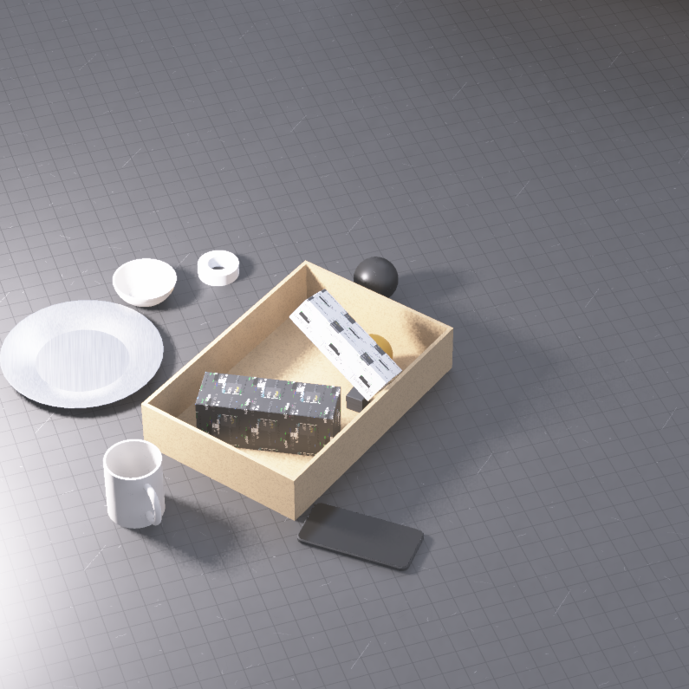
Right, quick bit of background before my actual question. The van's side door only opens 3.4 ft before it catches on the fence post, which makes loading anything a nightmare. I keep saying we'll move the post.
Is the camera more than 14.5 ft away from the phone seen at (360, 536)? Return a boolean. false
